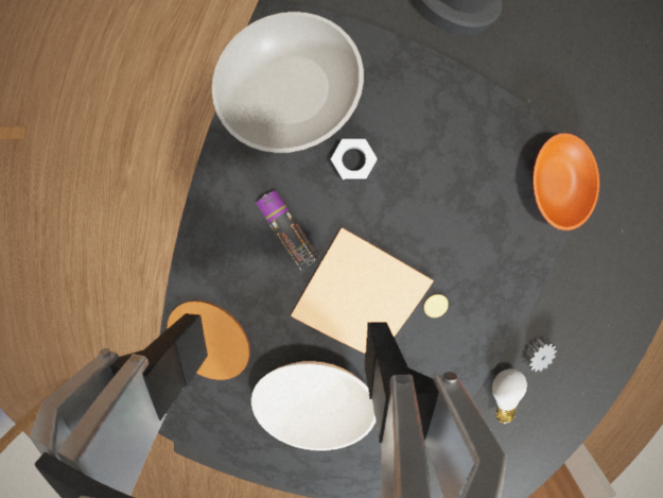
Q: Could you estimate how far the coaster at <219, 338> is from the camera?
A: Estimated at 29.8cm.
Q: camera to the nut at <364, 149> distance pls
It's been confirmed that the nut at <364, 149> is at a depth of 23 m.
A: Roughly 23.1cm. The 23 m figure must have the wrong number or unit.
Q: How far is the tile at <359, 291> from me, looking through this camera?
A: Maybe 27.4cm.
